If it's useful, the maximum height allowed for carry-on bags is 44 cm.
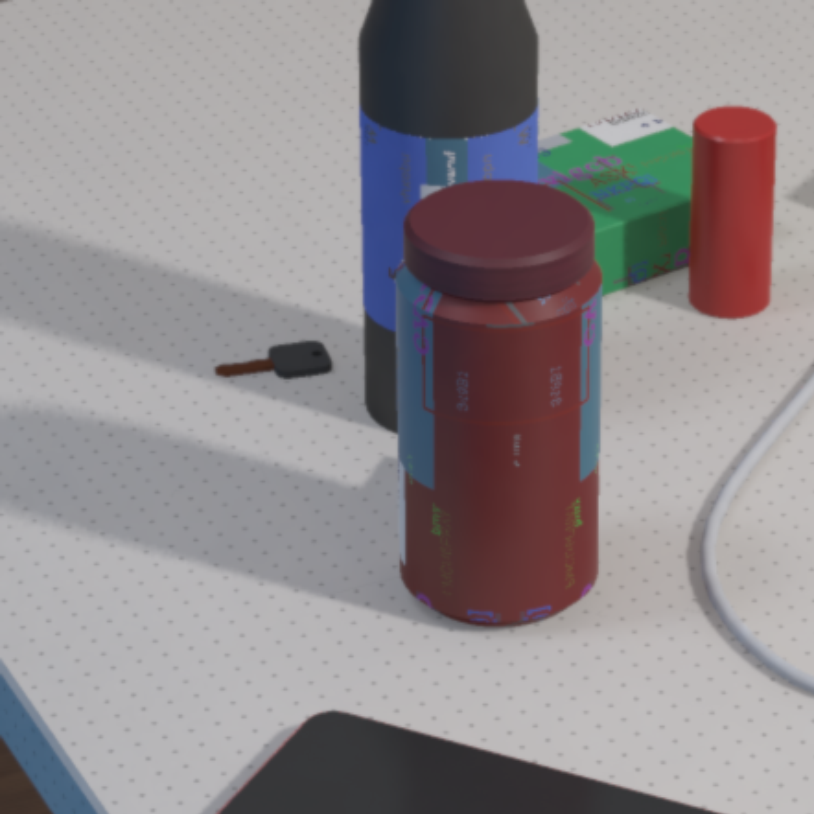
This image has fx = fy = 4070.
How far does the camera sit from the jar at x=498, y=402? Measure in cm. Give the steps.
Actual span ≈ 6.2 cm
Endpoints: (398, 403), (599, 403)
Span in pixels = 599 − 398 = 201 px
Distance from the camera = focal length × actual span ÷ span in pixels = 4070 × 6.2 ÷ 201 = 125.5 cm
